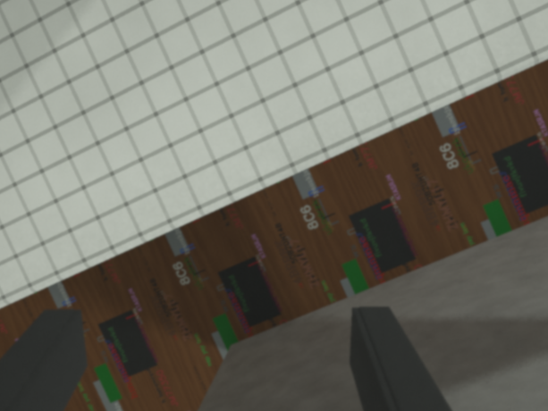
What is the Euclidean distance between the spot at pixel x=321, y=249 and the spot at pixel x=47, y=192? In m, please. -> 0.948 m
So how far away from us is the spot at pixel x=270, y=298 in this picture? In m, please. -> 1.238 m
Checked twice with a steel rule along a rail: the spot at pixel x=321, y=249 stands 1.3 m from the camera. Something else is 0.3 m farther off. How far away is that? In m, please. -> 1.6 m
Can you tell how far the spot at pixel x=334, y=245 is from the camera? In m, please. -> 1.295 m
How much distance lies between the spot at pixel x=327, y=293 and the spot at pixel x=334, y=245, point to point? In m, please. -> 0.121 m
